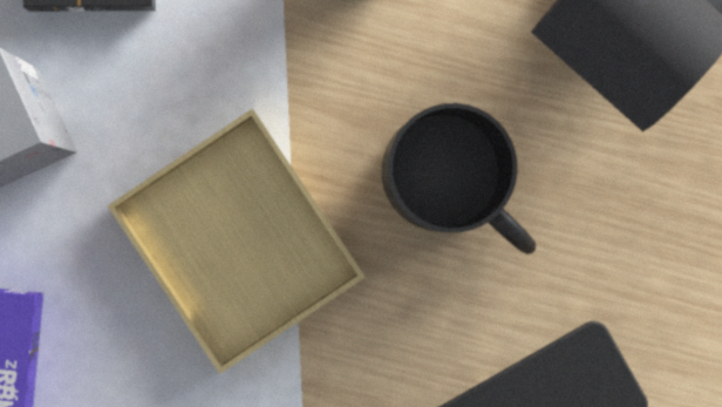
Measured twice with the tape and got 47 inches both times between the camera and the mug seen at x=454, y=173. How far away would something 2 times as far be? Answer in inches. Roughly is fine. 94 inches
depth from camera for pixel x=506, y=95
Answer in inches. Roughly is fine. 47 inches
